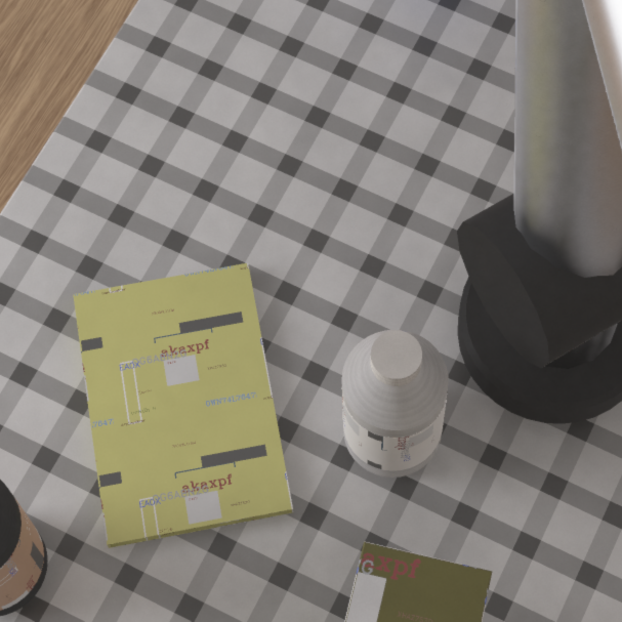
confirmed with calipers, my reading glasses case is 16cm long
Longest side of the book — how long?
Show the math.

Depth ~ 110.7 cm
Endpoints: (155, 280), (200, 530)
Apparent size = sqrt((200 - 155)**2 + (530 - 280)**2) = 254 px
Focal length ~ 1690 px
True size = depth * apparent size / focal length = 110.7 * 254 / 1690 = 16.6 cm
